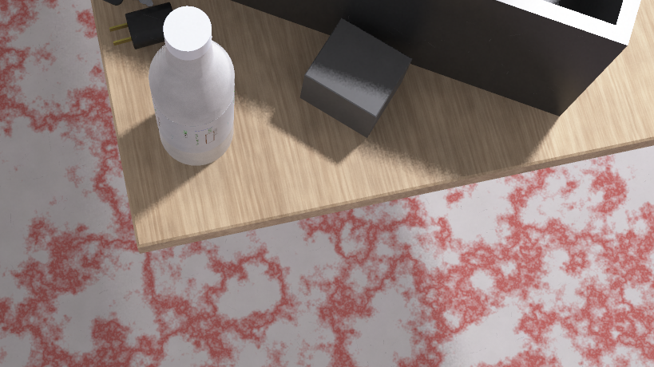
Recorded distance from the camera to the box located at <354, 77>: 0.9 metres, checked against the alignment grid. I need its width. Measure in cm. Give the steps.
Depth = 90.0 cm (given)
Edge pixels: (317, 55), (390, 99)
Span in the image = sqrt((390 - 317)^2 + (99 - 55)^2) = 85 px
Focal length ≈ 1170 px
Real span = depth * span in the image / focal length = 90.0 * 85 / 1170 = 6.5 cm
